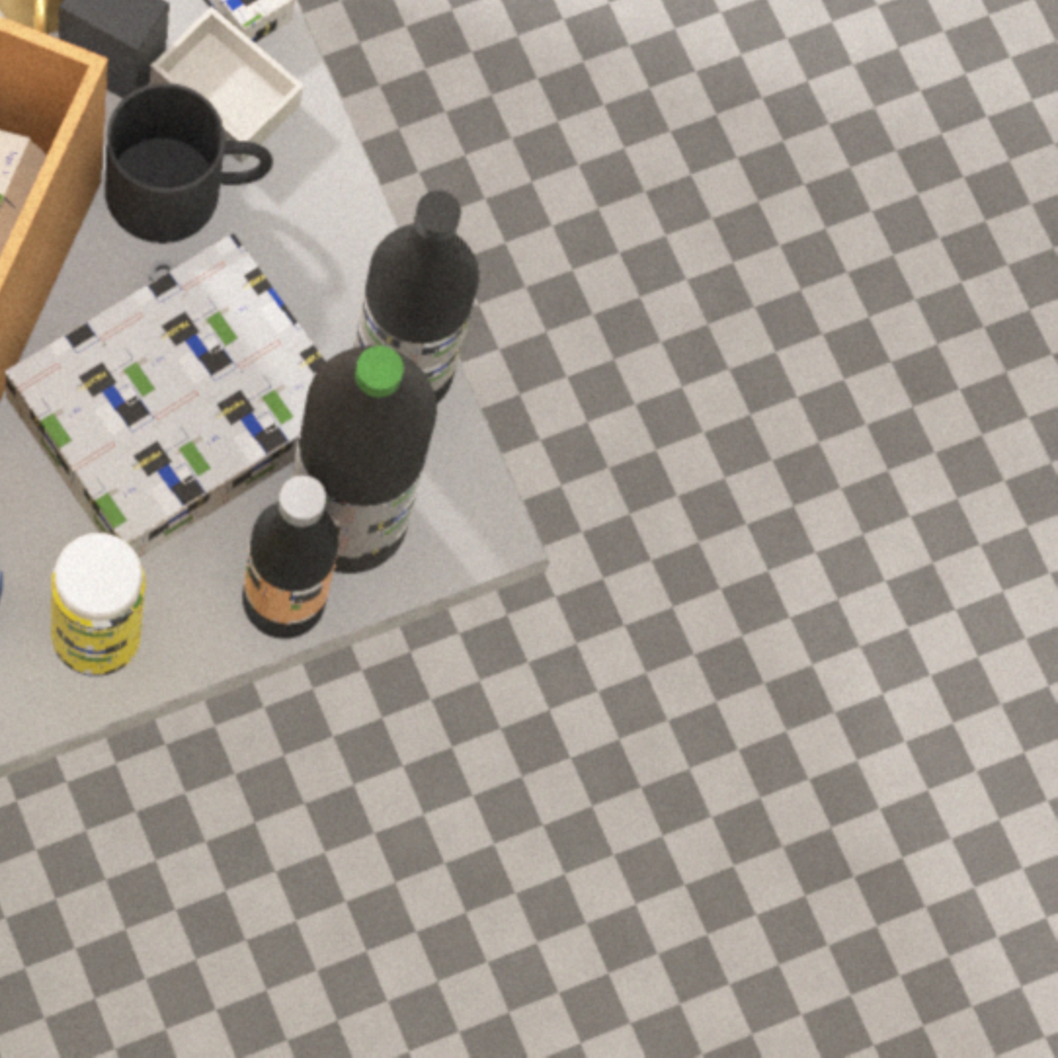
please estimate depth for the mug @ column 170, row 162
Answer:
3.2m
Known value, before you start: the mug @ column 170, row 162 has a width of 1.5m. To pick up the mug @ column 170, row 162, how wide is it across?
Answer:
1.5m can't be right. It looks like about 0.1m.
